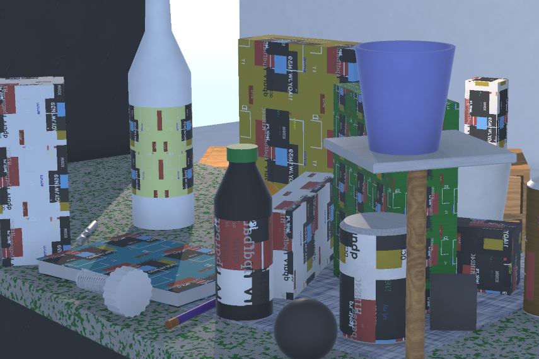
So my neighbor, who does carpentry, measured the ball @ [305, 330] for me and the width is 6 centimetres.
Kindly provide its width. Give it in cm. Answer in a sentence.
The answer is 6 centimetres.

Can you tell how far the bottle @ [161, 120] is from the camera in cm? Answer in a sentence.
That's 184 centimetres.

